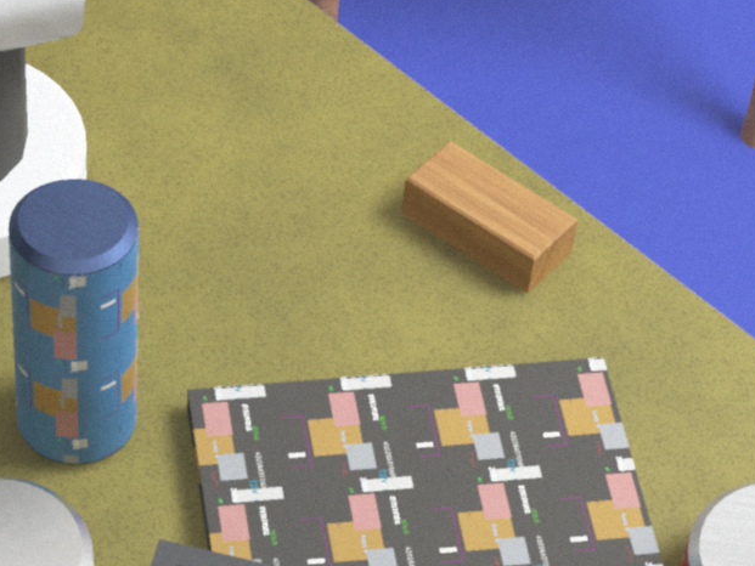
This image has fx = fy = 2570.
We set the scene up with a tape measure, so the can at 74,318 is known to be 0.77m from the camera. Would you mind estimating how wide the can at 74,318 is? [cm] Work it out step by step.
Distance from the camera = 77.0 cm (given)
Opposite edges: (12, 321), (136, 321)
Apparent size = 136 - 12 = 124 px
True size = distance from the camera * apparent size / focal length = 77.0 * 124 / 2570 = 3.7 cm
